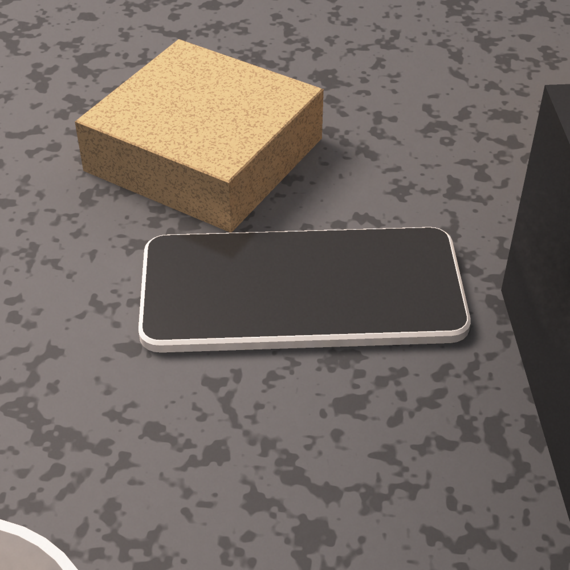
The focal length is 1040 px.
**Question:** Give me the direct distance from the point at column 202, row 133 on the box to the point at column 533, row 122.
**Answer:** 20 cm

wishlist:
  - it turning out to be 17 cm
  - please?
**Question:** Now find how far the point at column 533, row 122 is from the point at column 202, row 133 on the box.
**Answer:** 20 cm

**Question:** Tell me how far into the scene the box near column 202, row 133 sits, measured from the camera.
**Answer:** 54 cm

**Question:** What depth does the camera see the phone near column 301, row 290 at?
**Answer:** 50 cm

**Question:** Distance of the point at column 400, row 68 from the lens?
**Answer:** 65 cm

